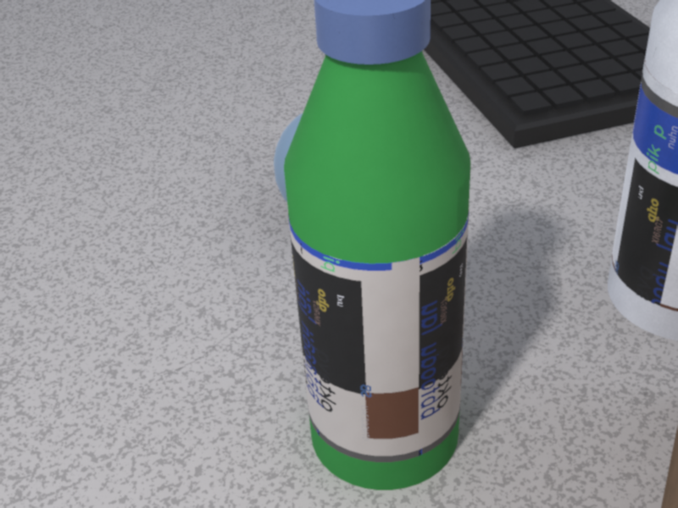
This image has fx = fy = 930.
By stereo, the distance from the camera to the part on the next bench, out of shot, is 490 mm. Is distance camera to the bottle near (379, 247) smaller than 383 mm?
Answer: yes
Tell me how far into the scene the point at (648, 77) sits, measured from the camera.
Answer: 328 mm
